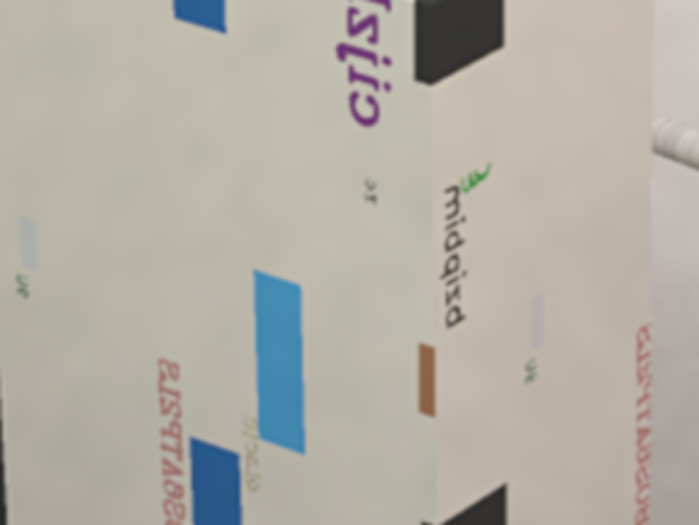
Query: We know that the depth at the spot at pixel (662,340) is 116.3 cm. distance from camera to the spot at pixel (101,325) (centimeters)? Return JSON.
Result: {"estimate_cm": 96.2}
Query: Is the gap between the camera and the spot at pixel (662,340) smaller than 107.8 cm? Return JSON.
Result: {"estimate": false}
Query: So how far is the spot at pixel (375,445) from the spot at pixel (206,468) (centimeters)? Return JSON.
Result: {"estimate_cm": 4.4}
